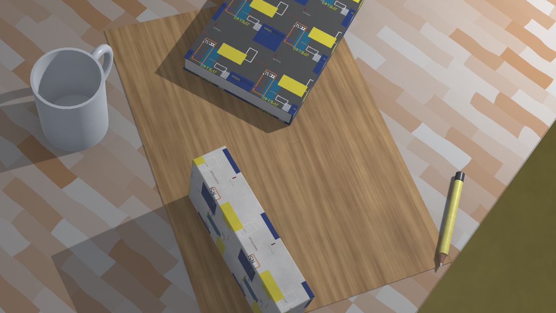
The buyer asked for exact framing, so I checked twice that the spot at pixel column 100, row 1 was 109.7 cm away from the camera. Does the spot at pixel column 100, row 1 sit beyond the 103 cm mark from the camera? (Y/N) Y.
